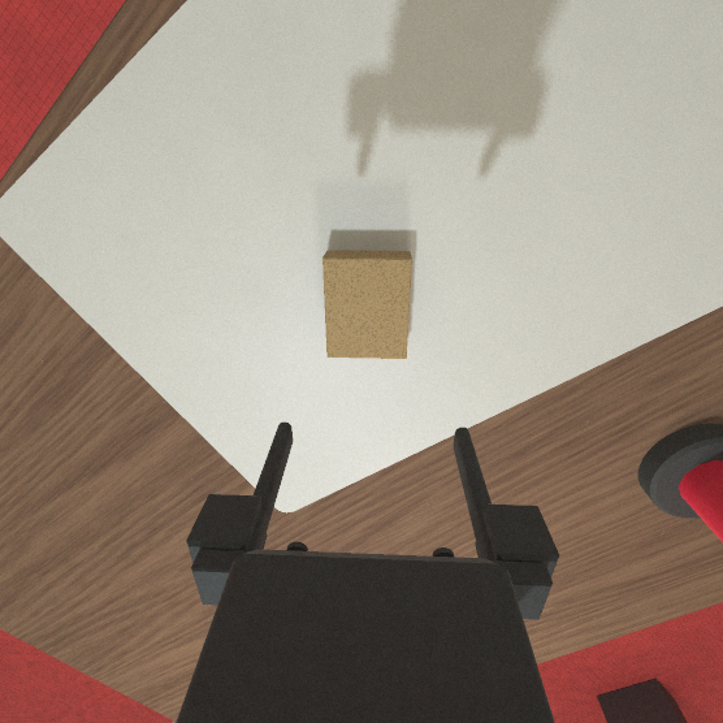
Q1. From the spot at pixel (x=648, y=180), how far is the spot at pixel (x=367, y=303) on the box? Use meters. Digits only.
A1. 0.195

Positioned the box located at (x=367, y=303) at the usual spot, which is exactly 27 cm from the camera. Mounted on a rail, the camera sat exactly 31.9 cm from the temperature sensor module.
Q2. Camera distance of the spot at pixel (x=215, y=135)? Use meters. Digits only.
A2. 0.253

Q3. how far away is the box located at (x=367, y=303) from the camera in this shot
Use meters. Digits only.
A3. 0.27

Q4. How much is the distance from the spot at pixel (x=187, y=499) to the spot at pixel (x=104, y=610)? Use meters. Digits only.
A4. 0.243

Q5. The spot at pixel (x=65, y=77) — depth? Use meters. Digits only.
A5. 0.804

